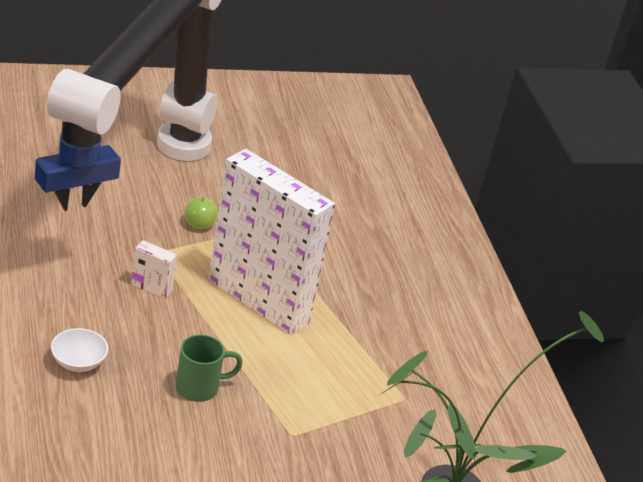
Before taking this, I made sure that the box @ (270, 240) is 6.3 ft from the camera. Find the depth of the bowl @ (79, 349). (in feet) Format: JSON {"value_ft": 6.2}
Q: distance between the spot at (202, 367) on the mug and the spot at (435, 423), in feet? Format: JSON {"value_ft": 1.1}
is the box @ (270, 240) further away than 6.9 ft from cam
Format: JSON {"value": false}
